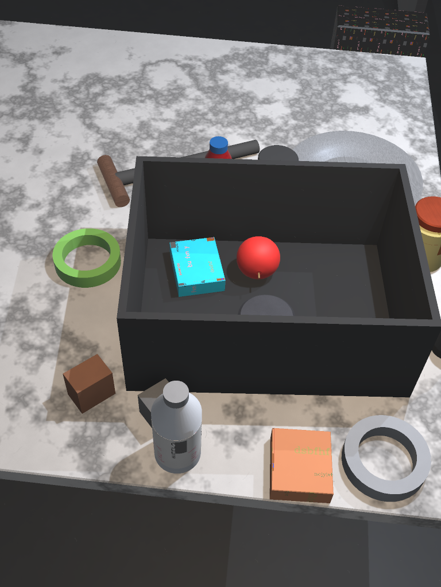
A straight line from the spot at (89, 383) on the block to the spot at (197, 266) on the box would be 26.9 cm long.
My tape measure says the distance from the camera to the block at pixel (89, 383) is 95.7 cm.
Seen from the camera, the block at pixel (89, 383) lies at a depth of 95.7 cm.
